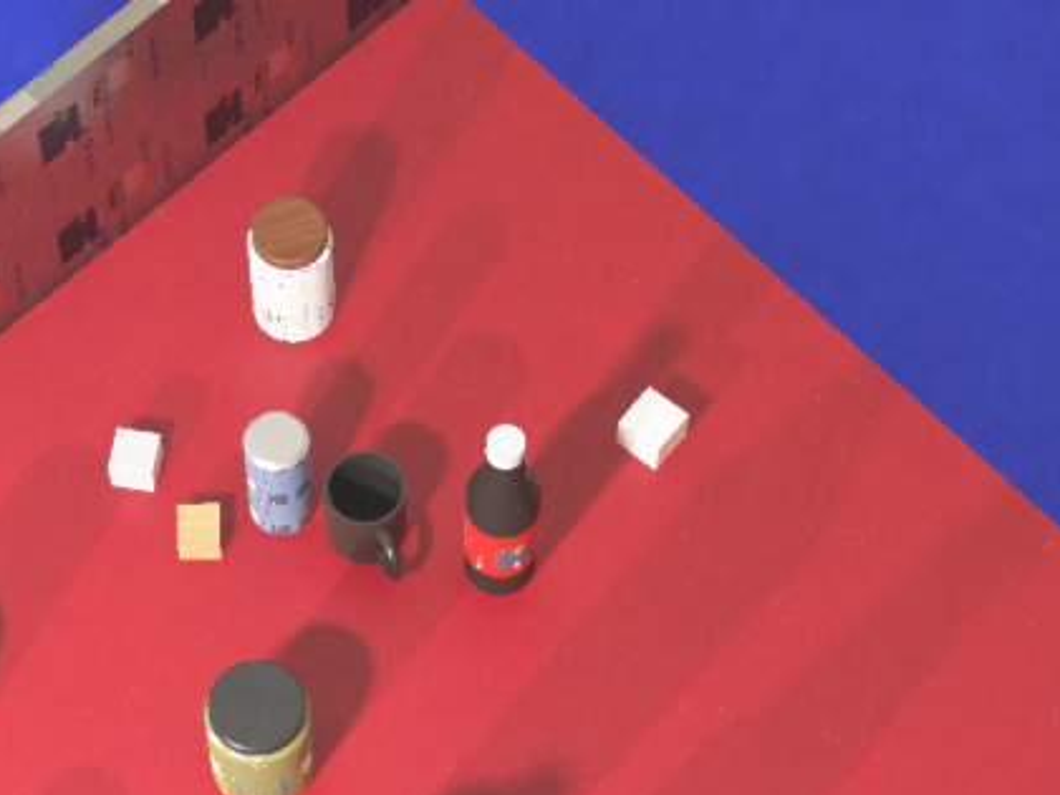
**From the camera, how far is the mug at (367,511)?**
approx. 3 m

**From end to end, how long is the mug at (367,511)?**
approx. 0.09 m

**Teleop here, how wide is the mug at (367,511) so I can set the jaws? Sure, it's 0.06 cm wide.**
Roughly 0.06 m. The 0.06 cm figure must have the wrong number or unit.

